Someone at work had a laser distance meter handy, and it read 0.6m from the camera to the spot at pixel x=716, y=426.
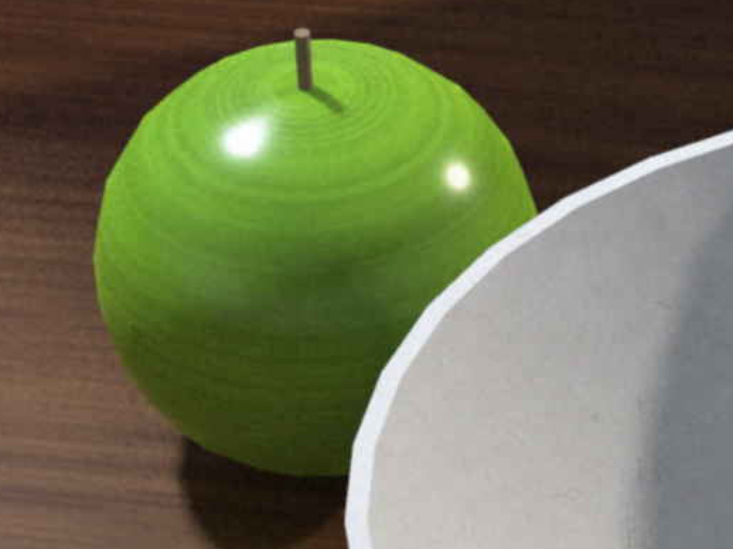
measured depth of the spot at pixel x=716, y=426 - 0.6m
